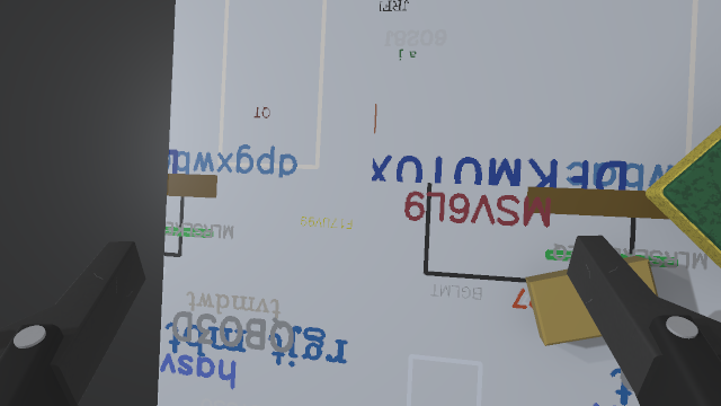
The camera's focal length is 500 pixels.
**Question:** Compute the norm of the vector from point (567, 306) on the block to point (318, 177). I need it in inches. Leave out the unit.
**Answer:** 5.1

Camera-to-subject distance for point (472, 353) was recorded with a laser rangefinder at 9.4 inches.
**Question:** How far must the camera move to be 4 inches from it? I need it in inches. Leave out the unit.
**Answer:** 5.4

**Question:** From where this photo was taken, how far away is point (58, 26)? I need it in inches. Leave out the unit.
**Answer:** 54.5

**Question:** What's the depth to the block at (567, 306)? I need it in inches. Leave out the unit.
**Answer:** 8.4

